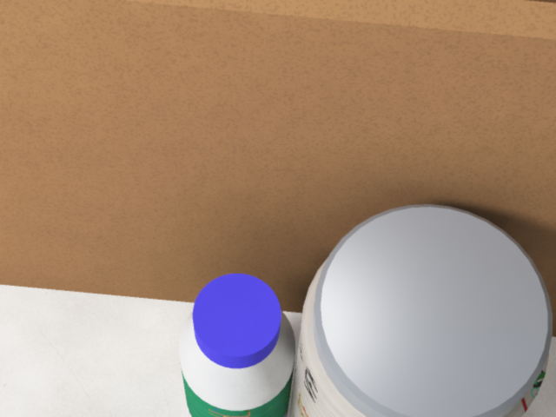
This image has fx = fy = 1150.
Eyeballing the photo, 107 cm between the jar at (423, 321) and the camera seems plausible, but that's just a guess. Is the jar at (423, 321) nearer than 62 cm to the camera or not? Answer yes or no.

Yes.

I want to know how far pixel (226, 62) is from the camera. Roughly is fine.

33 cm, roughly.

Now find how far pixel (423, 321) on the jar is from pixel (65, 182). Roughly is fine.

roughly 14 cm

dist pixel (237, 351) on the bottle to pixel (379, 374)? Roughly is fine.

I'd say 5 cm.

